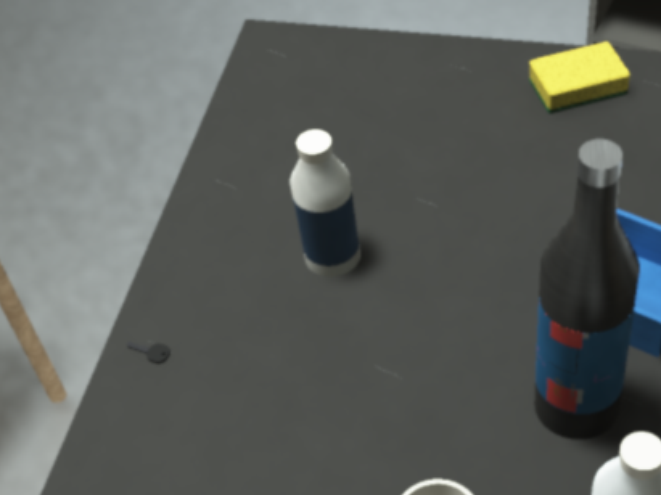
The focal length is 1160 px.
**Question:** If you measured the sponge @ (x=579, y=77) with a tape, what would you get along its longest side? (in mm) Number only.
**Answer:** 100

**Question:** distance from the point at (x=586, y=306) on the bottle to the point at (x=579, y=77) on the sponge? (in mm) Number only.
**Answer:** 473

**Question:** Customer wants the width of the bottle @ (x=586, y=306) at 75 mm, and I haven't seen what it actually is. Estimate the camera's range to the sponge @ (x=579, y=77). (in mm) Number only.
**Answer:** 1263

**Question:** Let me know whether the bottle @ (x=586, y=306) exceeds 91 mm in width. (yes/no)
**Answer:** no

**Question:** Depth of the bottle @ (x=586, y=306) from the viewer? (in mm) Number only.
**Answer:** 868

